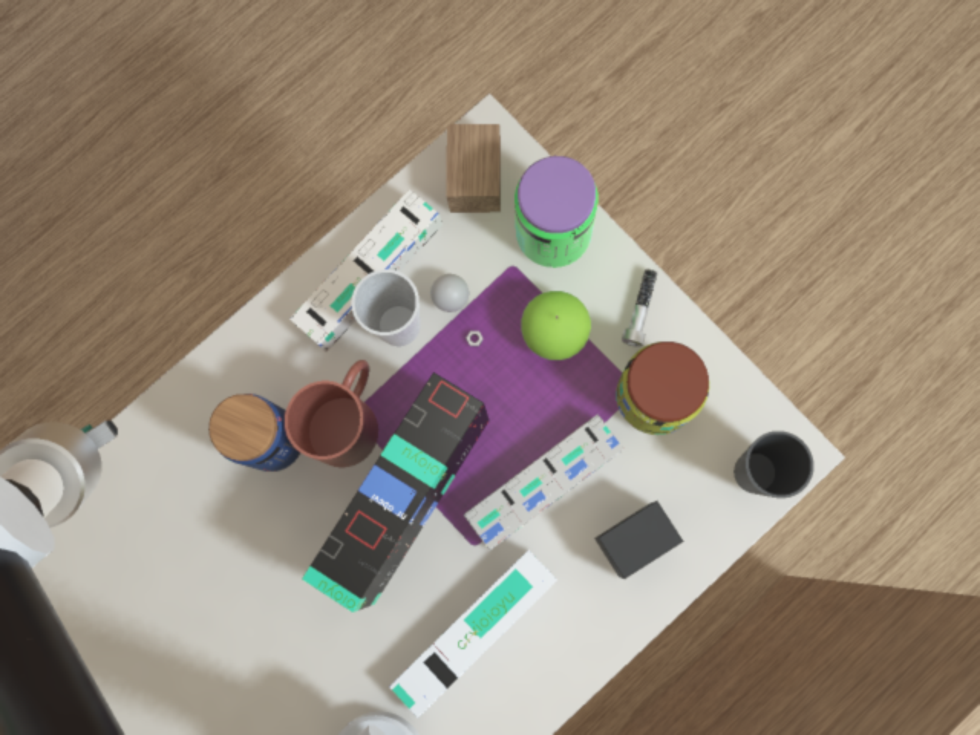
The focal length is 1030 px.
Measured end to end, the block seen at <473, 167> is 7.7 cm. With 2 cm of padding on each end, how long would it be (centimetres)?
11.7
